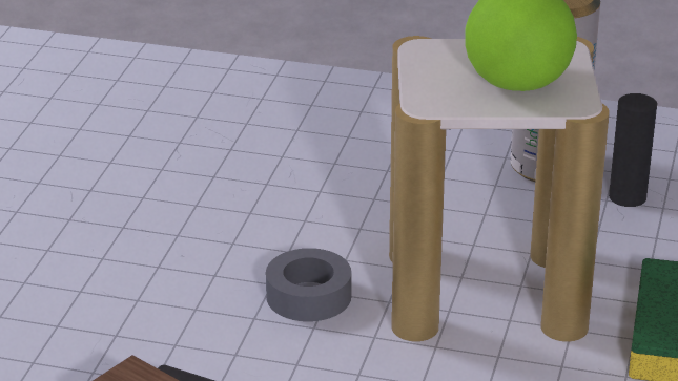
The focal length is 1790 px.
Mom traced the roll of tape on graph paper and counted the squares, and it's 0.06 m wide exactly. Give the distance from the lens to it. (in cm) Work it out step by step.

Real span = 6.0 cm (from the question)
Opposite edges: (266, 284), (350, 284)
Span in the image = 350 - 266 = 84 px
Depth = focal length * real span / span in the image = 1790 * 6.0 / 84 = 127.9 cm
